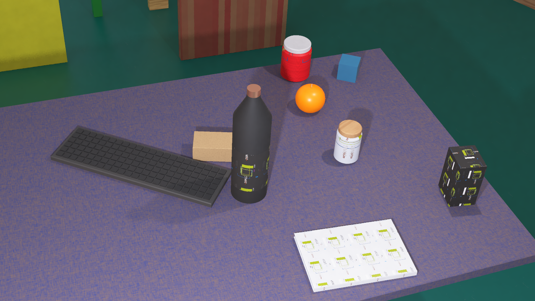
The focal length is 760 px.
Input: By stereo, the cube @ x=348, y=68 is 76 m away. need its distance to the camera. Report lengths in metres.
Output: 76 m can't be right. It looks like about 2.19 m.
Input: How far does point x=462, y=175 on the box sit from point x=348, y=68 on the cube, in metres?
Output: About 0.55 m.
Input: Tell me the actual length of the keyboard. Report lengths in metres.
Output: About 0.43 m.
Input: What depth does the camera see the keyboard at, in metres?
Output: About 1.87 m.
